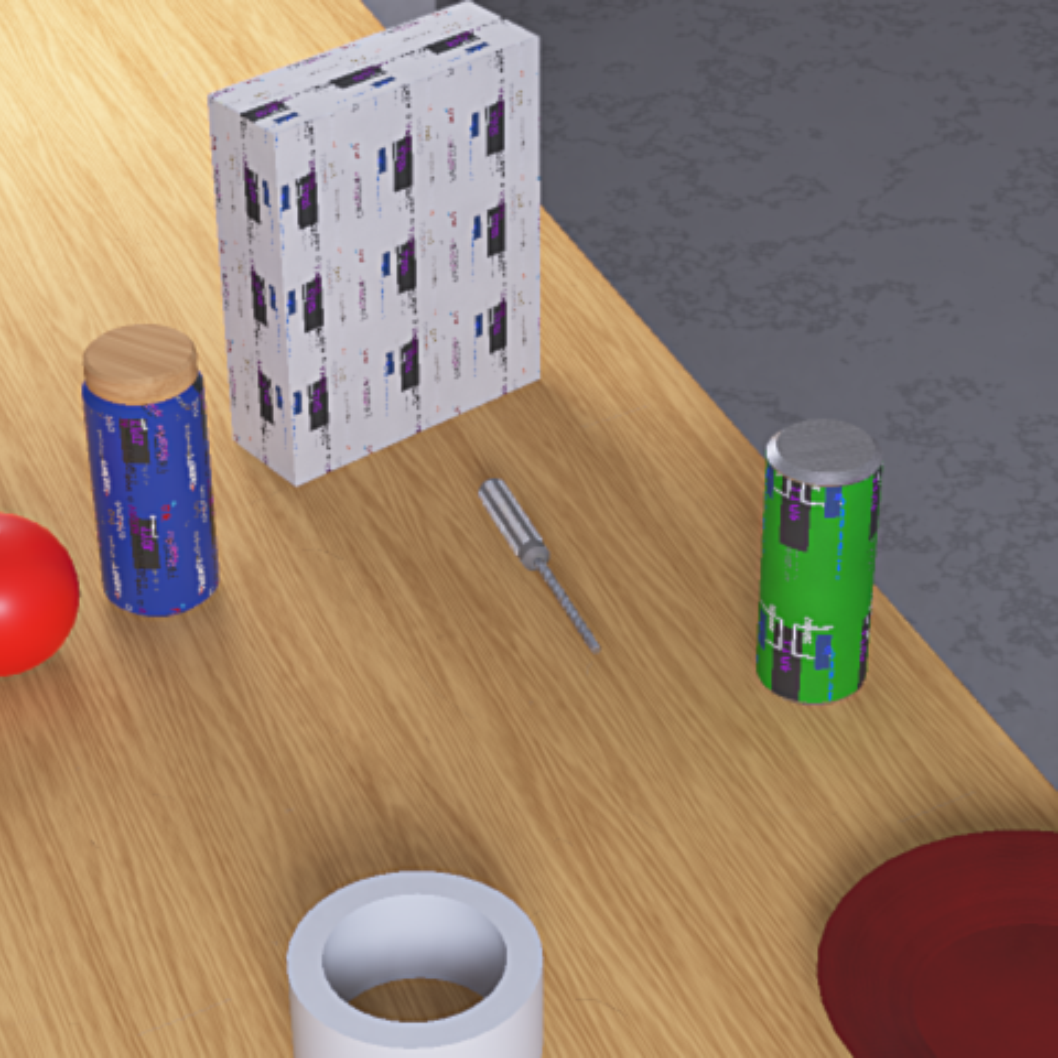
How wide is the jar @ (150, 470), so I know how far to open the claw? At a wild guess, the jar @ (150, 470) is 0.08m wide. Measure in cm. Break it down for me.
Depth ~ 142.5 cm
Endpoints: (90, 475), (211, 465)
Size in the image = sqrt((211 - 90)**2 + (475 - 465)**2) = 121 px
Focal length ~ 2900 px
Physical size = depth * size in the image / focal length = 142.5 * 121 / 2900 = 5.9 cm
